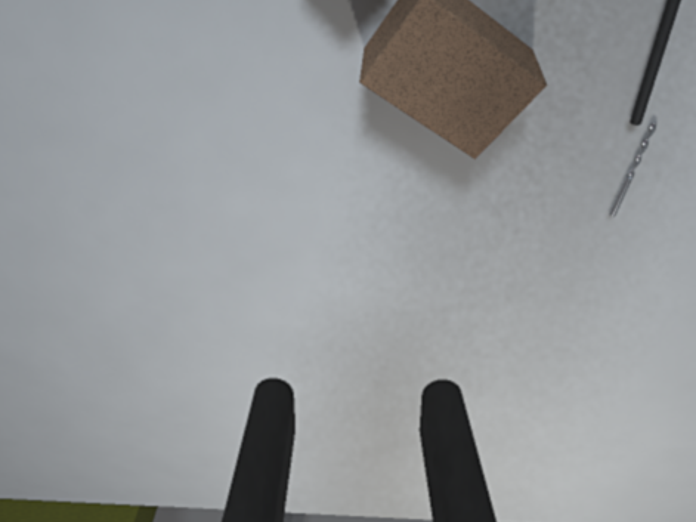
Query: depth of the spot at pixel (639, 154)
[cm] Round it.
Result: About 35 centimetres
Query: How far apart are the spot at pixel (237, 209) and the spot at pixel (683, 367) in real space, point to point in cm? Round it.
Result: About 38 centimetres
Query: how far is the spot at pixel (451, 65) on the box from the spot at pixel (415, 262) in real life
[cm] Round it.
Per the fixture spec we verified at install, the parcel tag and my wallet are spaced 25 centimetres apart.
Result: About 17 centimetres
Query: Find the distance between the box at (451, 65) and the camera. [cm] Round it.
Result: About 28 centimetres
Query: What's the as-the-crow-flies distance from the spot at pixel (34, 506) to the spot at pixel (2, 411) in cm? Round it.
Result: About 157 centimetres
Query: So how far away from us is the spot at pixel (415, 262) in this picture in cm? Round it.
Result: About 43 centimetres
